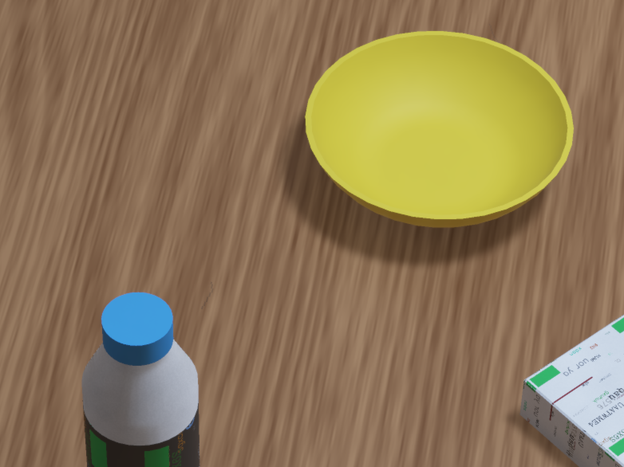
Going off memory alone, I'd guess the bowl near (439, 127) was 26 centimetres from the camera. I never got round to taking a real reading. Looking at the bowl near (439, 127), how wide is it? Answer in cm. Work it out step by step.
Distance from the camera ~ 139.9 cm
Endpoints: (306, 129), (573, 129)
Apparent size = 573 - 306 = 267 px
Focal length ~ 2800 px
Physical size = distance from the camera * apparent size / focal length = 139.9 * 267 / 2800 = 13.3 cm
